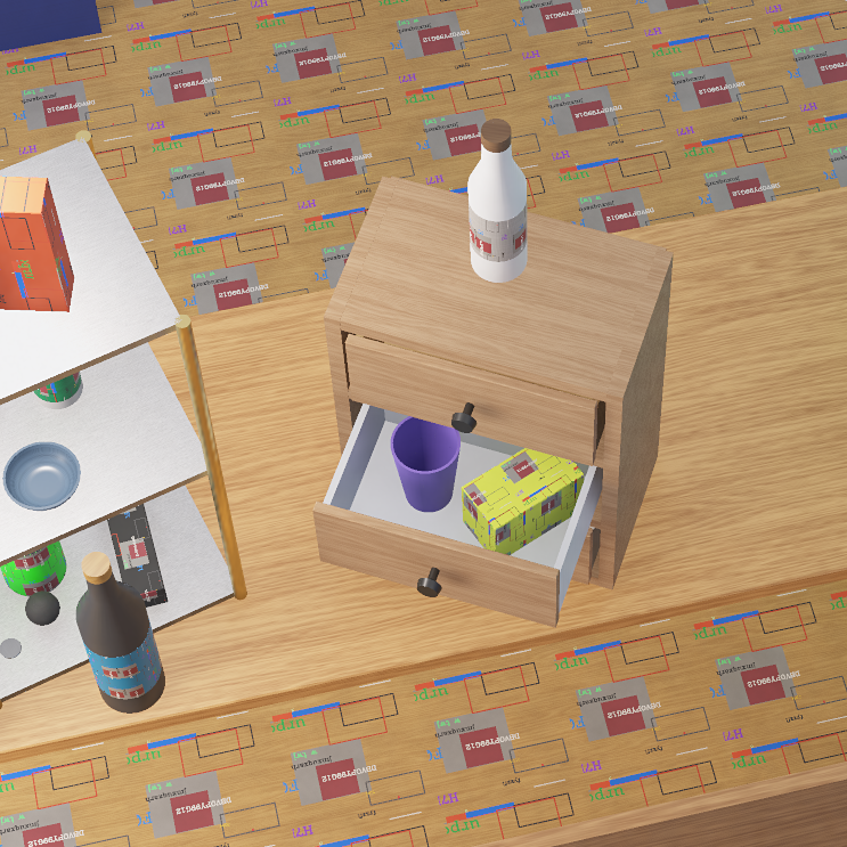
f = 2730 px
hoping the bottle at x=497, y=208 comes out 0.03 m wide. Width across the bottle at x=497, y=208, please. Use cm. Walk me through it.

Depth: about 277.7 cm
Endpoints: (469, 200), (526, 200)
Span in pixels = 526 - 469 = 57 px
True span = depth * span in pixels / focal length = 277.7 * 57 / 2730 = 5.8 cm
